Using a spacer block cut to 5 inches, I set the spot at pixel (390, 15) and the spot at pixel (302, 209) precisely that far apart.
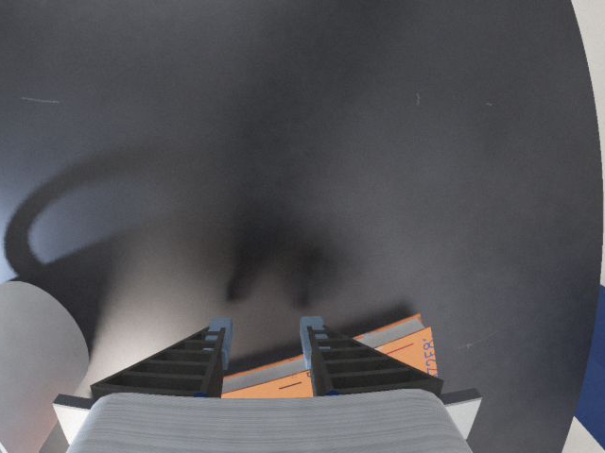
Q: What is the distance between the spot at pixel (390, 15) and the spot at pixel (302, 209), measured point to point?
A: 5 inches
